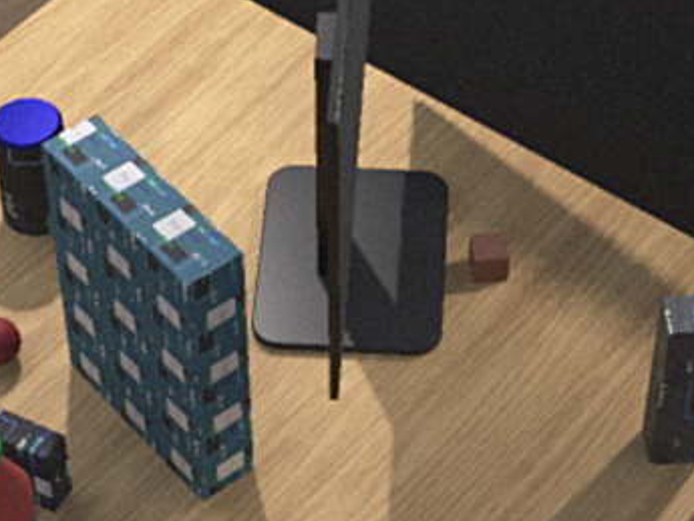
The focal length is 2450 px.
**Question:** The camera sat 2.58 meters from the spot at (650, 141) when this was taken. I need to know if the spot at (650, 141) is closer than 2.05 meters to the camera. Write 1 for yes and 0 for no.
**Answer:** 0

